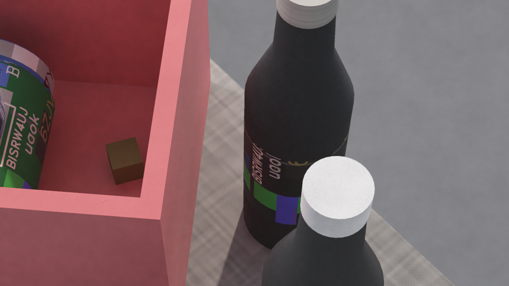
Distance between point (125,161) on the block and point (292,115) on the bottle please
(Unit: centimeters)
17.2 cm

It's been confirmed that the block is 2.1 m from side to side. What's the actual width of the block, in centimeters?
That 2.1 m doesn't fit this picture. I'd estimate 2.1 cm.

